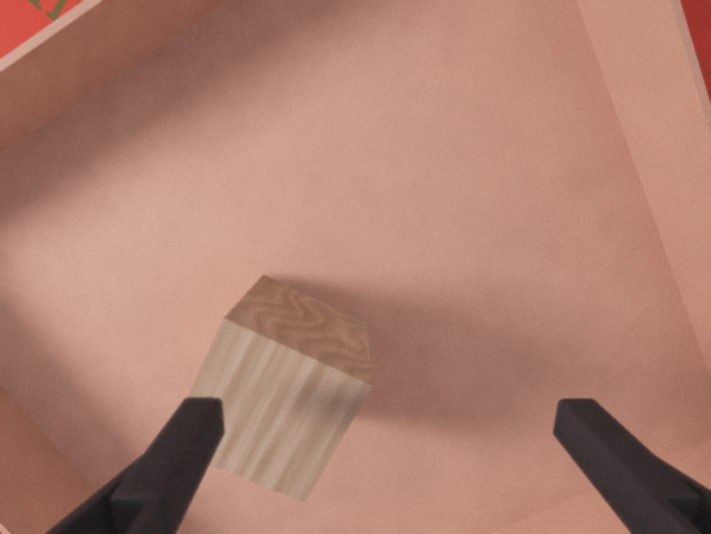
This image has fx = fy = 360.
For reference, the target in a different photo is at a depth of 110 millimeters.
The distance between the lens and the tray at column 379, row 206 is 126 millimeters.
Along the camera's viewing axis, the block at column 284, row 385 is 95 millimeters out.
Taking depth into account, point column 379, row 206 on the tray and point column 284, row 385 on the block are 67 millimeters apart.
